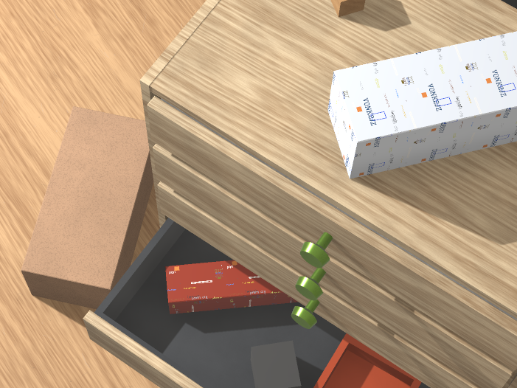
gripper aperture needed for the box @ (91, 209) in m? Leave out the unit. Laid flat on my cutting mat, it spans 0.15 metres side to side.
0.15
